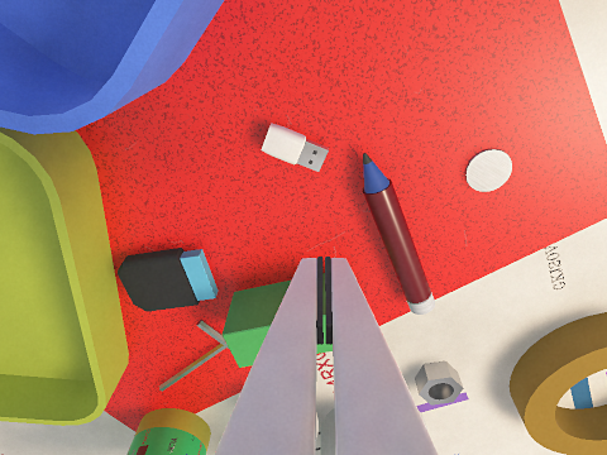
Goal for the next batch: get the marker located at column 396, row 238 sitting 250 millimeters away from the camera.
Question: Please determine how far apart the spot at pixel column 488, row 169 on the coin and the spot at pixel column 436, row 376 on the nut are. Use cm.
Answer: My estimate is 14 centimeters.

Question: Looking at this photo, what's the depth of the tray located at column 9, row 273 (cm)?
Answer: The depth is 23.7 centimeters.

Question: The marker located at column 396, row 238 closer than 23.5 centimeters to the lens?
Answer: yes

